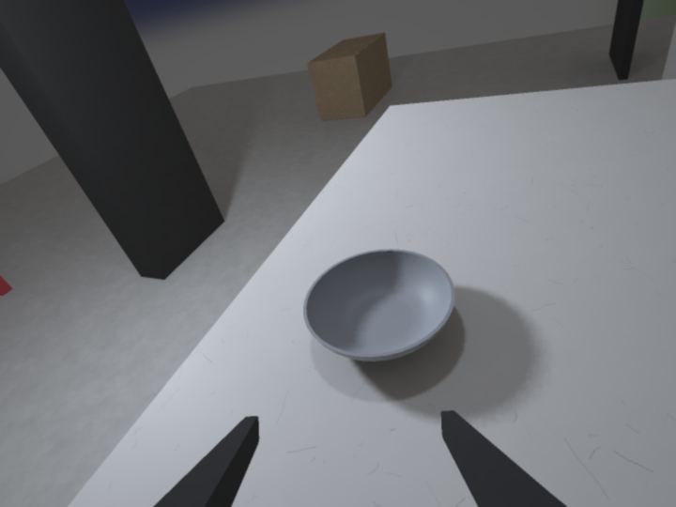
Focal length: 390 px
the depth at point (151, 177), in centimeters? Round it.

172 centimetres

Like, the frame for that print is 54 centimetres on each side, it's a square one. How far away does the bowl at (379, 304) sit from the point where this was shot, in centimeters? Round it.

38 centimetres

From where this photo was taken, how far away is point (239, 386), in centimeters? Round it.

35 centimetres

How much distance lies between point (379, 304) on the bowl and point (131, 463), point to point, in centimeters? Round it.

24 centimetres

